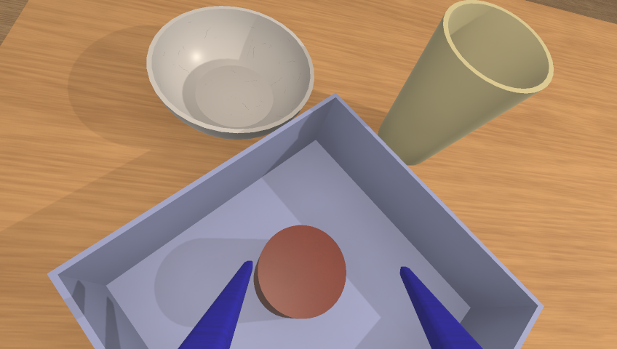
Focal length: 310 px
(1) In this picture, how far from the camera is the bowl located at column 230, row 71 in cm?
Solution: around 25.4 cm
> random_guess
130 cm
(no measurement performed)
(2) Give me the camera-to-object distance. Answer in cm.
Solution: around 25.4 cm
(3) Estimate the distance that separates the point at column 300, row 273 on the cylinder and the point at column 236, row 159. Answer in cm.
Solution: around 6.9 cm
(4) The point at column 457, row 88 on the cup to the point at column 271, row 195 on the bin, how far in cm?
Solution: around 13.4 cm
